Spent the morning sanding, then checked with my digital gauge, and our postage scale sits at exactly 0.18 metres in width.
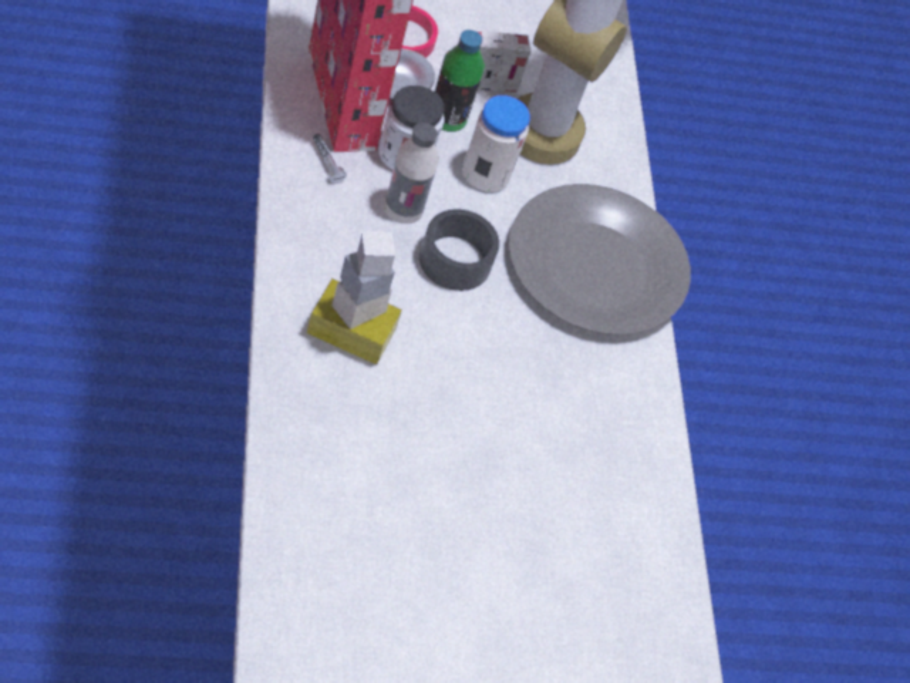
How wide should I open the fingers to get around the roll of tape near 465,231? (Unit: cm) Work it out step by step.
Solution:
Distance ≈ 187.9 cm
Endpoints: (424, 238), (493, 261)
Span in pixels = √((493 − 424)² + (261 − 238)²) = 73 px
Focal length ≈ 1510 px
Physical span = distance × span in pixels / focal length = 187.9 × 73 / 1510 = 9.1 cm
